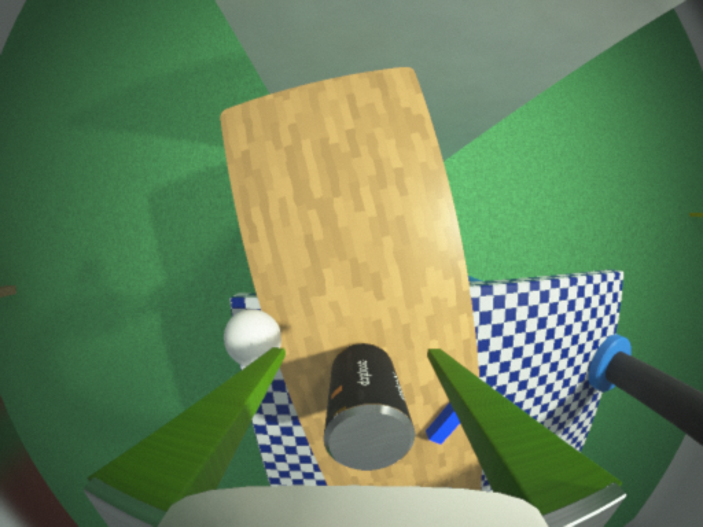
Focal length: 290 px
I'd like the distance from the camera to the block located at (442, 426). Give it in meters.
Around 0.287 metres
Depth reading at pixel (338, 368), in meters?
Around 0.253 metres
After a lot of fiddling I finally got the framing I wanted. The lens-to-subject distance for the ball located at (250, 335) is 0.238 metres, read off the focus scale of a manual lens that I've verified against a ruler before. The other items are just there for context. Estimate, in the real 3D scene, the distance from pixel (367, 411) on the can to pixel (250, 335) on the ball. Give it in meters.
Around 0.122 metres
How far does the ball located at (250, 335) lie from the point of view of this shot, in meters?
0.238 metres
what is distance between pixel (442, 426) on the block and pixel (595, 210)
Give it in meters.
Around 1.602 metres
